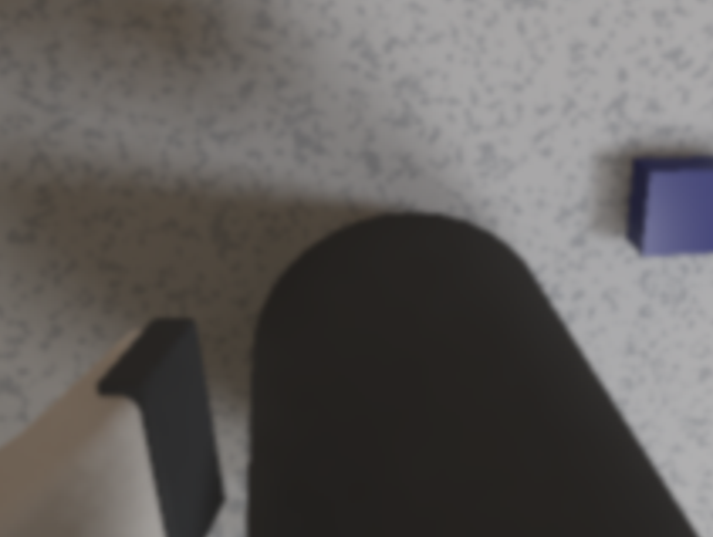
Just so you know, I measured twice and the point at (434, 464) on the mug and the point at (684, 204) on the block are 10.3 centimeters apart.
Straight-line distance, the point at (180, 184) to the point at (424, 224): 4.8 centimeters.
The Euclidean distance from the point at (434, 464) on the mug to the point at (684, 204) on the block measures 10.3 centimeters.
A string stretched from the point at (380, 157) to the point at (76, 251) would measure 6.1 centimeters.
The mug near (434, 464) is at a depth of 12.1 centimeters.
